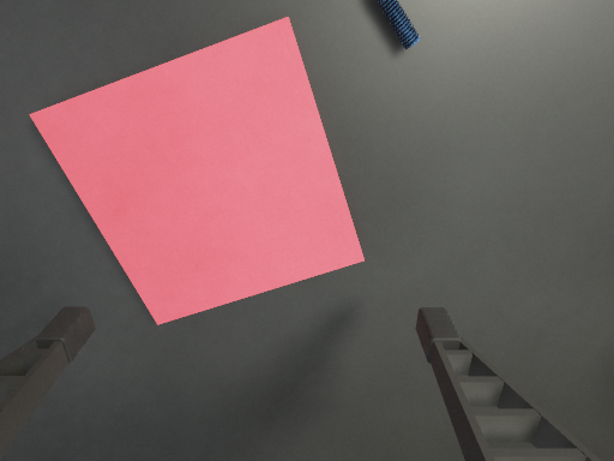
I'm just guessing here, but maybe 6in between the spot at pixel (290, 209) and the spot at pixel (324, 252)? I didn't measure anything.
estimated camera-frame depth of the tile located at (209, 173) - 6in
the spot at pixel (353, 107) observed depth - 6in
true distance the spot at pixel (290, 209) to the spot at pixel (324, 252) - 1in
